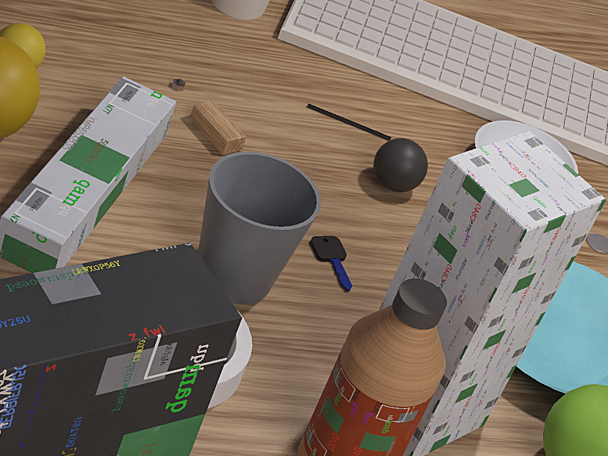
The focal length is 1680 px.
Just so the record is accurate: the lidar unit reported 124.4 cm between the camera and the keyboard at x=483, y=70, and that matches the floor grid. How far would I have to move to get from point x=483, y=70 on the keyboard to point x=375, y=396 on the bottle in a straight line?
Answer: Approximately 44.7 cm.
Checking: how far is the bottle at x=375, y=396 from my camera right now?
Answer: Approximately 85.7 cm.
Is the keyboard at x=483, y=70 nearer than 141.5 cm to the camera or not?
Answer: Yes.
